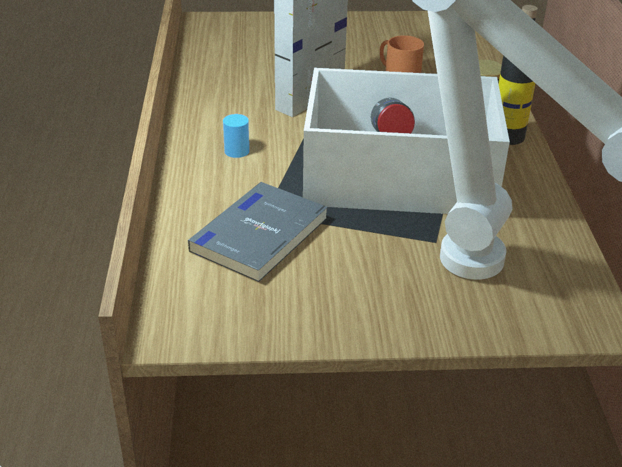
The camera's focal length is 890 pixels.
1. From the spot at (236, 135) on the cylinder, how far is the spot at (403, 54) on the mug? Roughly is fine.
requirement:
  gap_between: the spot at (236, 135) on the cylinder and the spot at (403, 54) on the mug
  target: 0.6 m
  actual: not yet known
0.5 m.
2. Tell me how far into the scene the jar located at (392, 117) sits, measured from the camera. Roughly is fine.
1.8 m.
